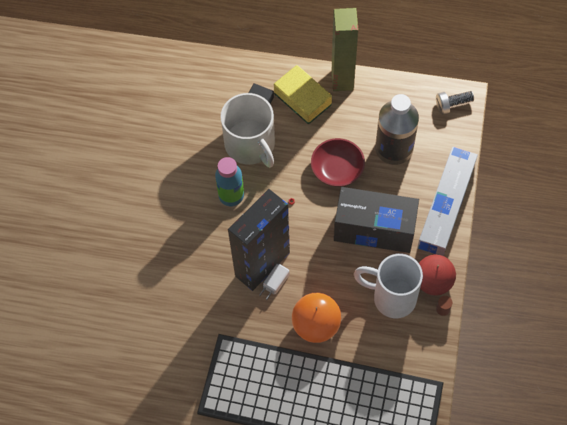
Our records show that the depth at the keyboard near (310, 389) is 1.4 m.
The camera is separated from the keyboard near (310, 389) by 1.4 m.
